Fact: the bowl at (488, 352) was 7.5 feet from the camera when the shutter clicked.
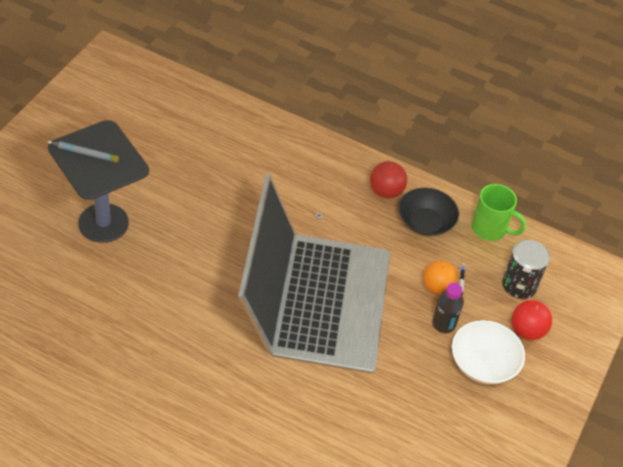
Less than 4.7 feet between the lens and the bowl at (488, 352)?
No.
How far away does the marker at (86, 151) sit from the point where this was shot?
7.4 feet.
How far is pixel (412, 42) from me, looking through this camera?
12.7 feet.
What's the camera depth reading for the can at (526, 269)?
7.5 feet.
